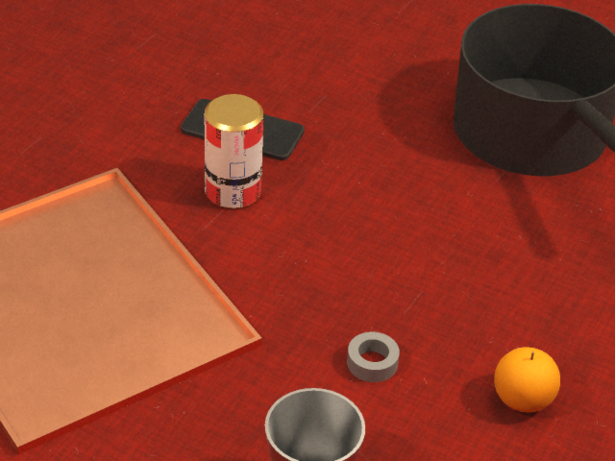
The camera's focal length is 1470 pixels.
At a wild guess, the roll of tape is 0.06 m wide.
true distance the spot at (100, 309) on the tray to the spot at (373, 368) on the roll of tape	0.3 m
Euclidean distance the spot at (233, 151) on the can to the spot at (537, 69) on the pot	0.47 m
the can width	0.06 m
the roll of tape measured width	0.05 m
